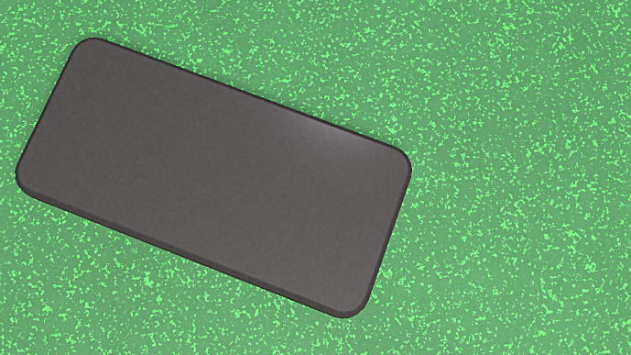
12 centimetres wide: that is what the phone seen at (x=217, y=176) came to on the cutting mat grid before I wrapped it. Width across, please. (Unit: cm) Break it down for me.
Actual span: about 12.0 cm (given)
No estimate is needed, so the answer is 12.0 cm.
